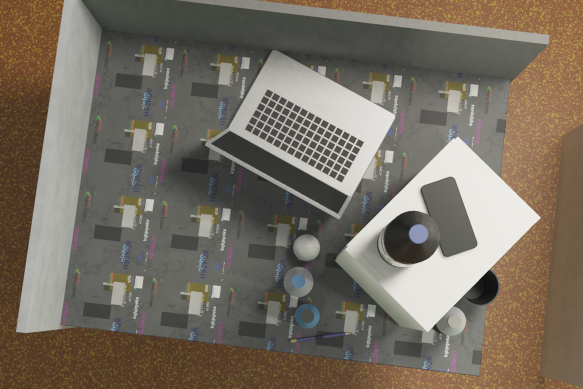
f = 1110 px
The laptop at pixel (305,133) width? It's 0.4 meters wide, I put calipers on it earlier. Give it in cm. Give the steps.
Actual span ≈ 40.0 cm (given)
So the width is 40.0 cm.
